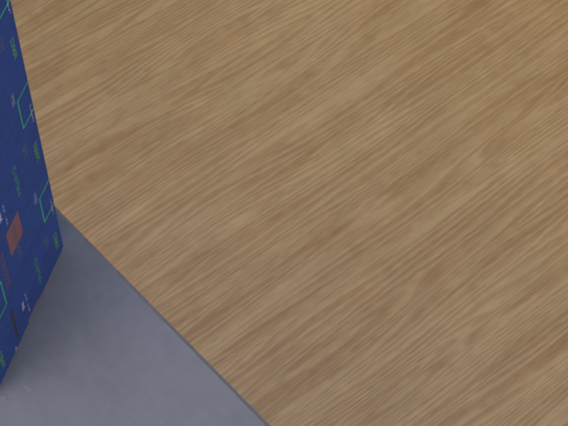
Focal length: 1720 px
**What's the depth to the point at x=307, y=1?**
200 cm

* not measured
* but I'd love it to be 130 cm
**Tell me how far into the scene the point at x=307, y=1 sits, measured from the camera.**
200 cm

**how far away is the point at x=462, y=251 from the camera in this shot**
178.4 cm

